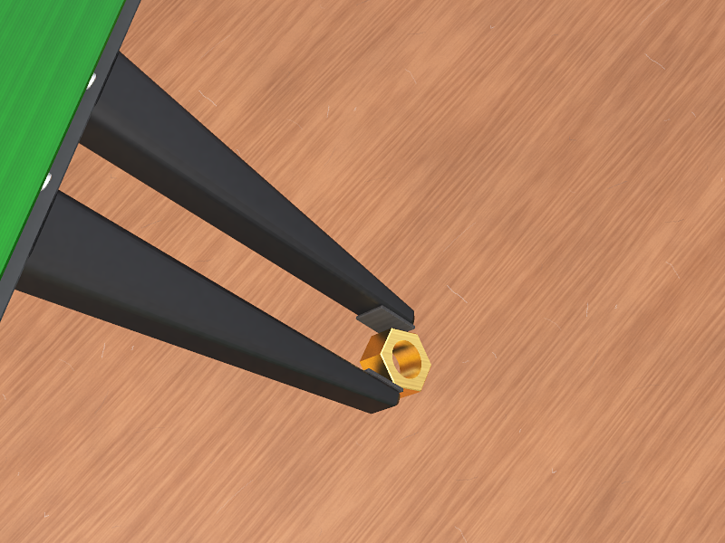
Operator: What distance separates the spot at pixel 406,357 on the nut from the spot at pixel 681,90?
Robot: ~0.298m
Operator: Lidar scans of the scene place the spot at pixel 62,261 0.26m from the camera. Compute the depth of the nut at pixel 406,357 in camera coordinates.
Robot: ~0.344m
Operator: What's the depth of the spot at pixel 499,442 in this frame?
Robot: ~0.51m
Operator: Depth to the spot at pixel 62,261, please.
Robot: 0.26m
